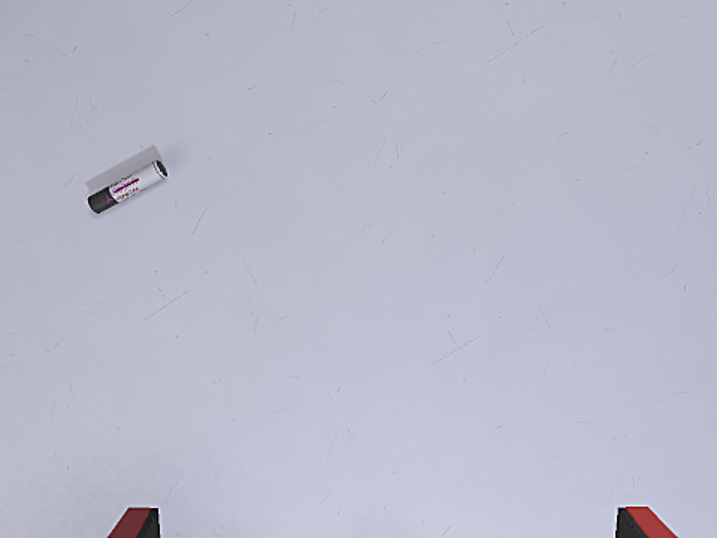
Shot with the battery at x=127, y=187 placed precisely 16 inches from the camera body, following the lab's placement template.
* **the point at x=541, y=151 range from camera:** 16.3 inches
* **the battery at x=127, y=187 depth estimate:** 16 inches
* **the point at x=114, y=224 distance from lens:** 16.7 inches
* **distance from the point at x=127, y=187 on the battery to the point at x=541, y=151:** 10.7 inches
